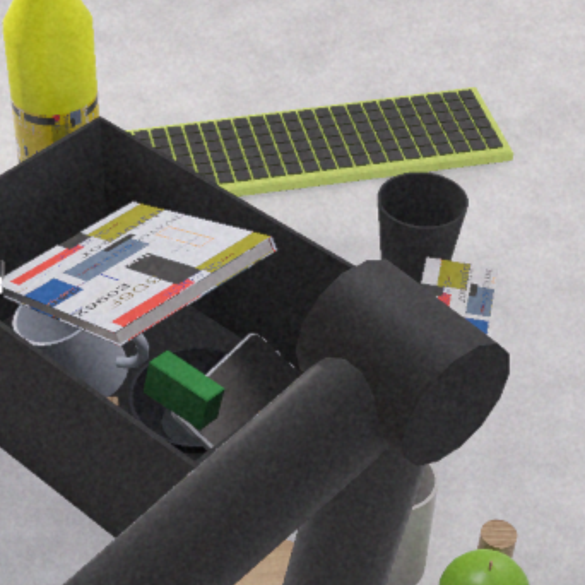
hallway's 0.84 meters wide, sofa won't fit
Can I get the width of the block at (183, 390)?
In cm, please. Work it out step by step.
Depth ≈ 123.2 cm
Opposite edges: (170, 409), (196, 370)
Size in pixels = √((196 − 170)² + (409 − 370)²) = 47 px
Focal length ≈ 1490 px
Actual size = depth × size in pixels ÷ focal length = 123.2 × 47 ÷ 1490 = 3.9 cm
